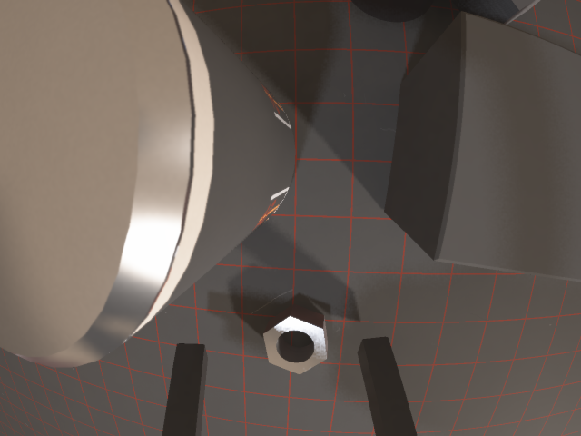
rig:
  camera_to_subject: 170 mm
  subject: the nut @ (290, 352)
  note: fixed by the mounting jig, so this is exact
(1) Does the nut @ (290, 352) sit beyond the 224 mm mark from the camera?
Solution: no
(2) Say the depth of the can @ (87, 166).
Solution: around 37 mm
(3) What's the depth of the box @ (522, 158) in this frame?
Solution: around 69 mm
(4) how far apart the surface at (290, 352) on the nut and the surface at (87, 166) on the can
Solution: around 157 mm
